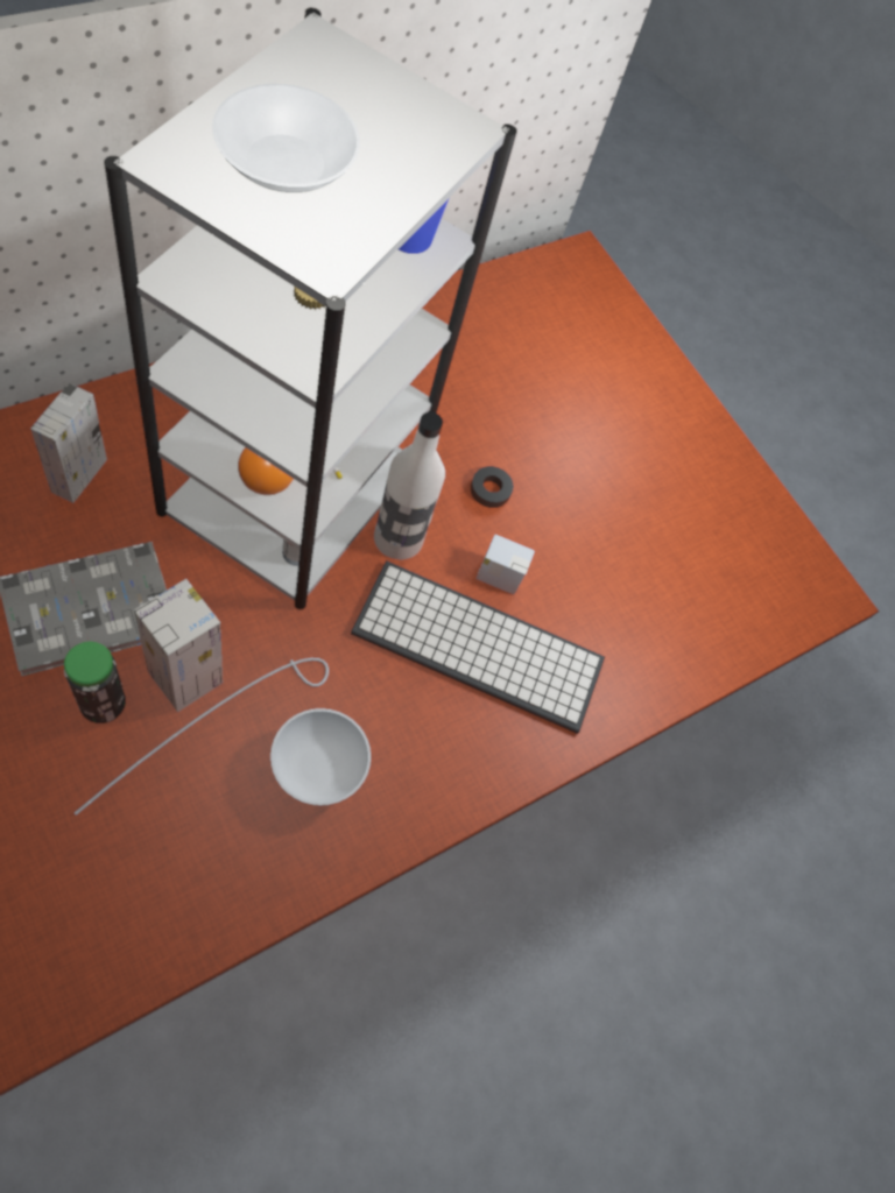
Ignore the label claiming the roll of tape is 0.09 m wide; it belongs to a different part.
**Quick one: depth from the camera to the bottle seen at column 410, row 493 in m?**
Relative to the camera, the bottle seen at column 410, row 493 sits at a depth of 1.34 m.

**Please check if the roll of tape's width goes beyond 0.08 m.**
no

